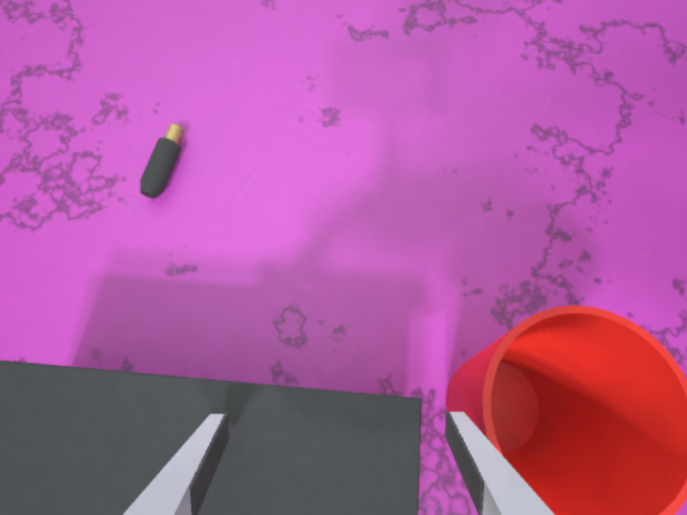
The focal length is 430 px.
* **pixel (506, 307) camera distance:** 11 inches
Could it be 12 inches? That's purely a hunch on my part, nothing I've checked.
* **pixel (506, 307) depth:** 11 inches
